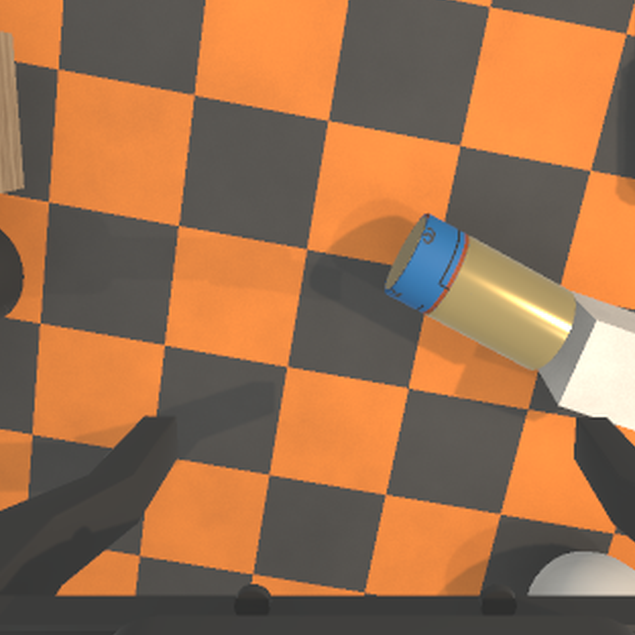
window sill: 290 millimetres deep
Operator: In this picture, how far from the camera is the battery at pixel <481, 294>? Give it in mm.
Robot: 187
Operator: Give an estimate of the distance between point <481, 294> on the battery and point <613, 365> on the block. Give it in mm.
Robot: 53
